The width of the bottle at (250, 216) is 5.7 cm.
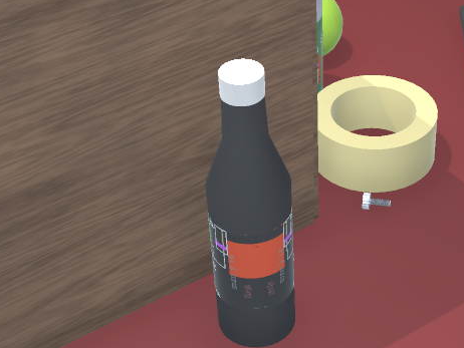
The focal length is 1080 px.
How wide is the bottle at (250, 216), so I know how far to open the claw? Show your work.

Actual size = 5.7 cm, as given
No estimate is needed, so the answer is 5.7 cm.
